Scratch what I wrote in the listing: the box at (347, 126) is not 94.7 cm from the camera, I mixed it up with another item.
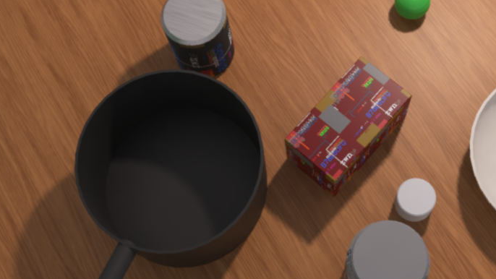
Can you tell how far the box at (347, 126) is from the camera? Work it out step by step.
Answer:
True size ≈ 8.6 cm
Edge pixels: (320, 100), (375, 149)
Size in pixels = √((375 - 320)² + (149 - 100)²) = 74 px
Focal length ≈ 830 px
Depth = focal length · true size / size in pixels = 830 · 8.6 / 74 = 96.5 cm
